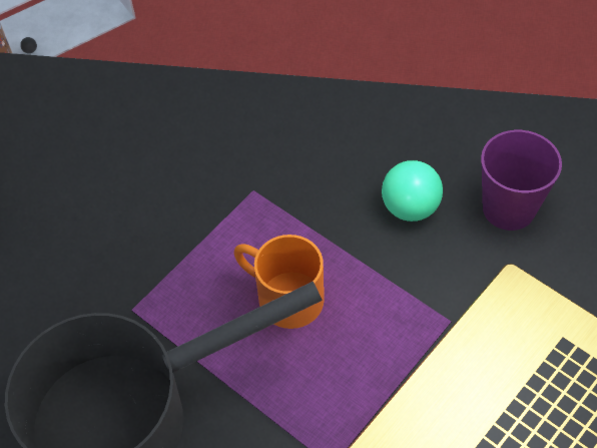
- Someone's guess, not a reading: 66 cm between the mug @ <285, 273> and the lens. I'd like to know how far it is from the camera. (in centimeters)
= 113
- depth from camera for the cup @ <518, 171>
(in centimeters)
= 116.7
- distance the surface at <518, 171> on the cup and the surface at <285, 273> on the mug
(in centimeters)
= 30.6
